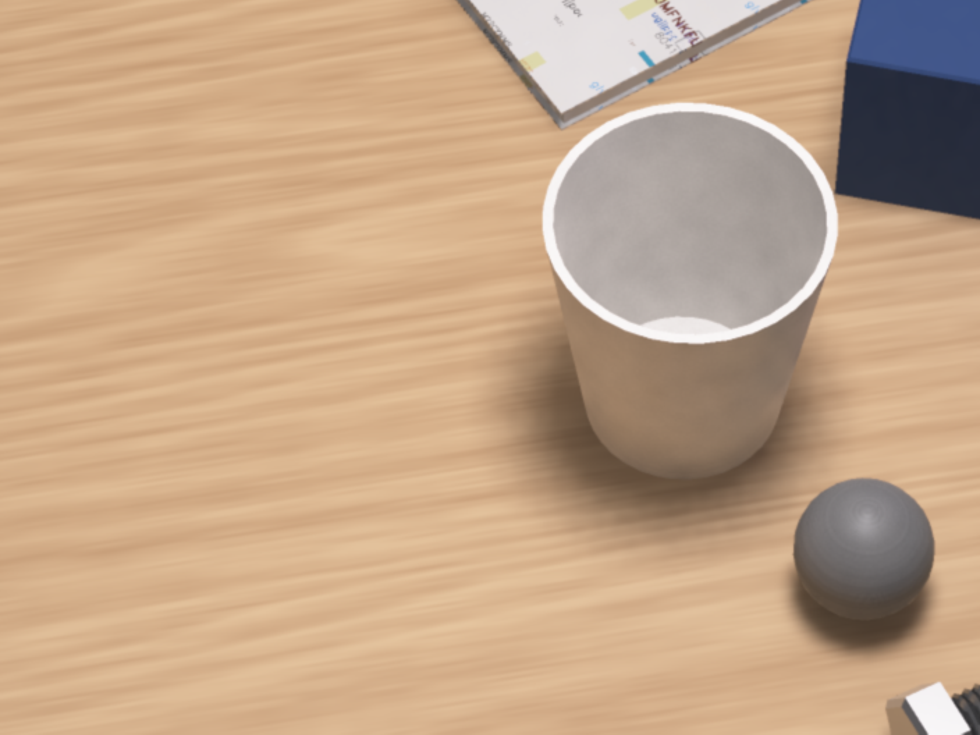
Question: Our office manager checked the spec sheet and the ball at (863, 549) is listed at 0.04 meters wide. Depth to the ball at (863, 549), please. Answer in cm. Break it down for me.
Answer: Physical size ≈ 4.0 cm (your figure)
Edge pixels: (801, 577), (927, 519)
Size in pixels = √((927 - 801)² + (577 - 519)²) = 139 px
Focal length ≈ 4600 px
Depth = focal length · physical size / size in pixels = 4600 · 4.0 / 139 = 132.4 cm
